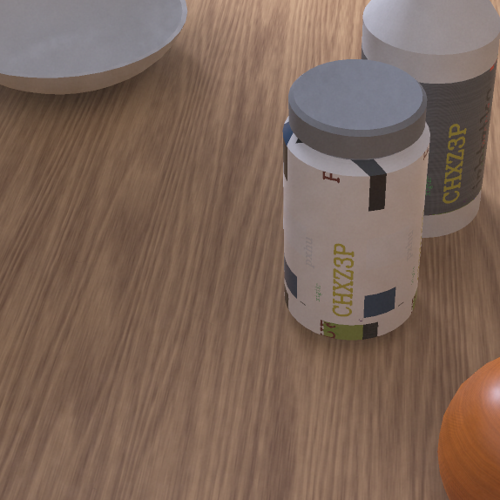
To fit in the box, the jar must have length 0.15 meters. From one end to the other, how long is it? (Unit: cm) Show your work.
Distance from the camera ≈ 50.5 cm
Edges: (356, 59), (356, 339)
Span in pixels = 339 − 59 = 280 px
Focal length ≈ 1130 px
True span = distance from the camera × span in pixels / focal length = 50.5 × 280 / 1130 = 12.5 cm
